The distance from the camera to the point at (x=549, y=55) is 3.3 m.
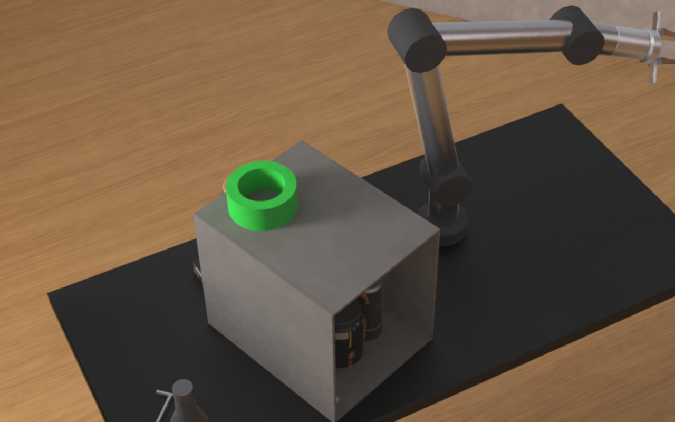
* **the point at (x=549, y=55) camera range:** 3.3 m
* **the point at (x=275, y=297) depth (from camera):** 1.5 m
